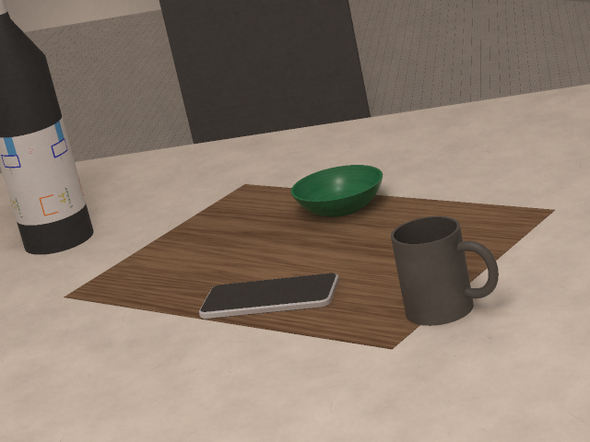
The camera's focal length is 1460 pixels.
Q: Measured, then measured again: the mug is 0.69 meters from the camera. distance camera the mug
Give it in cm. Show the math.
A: Depth ≈ 69.0 cm (given)
So the depth is 69.0 cm.
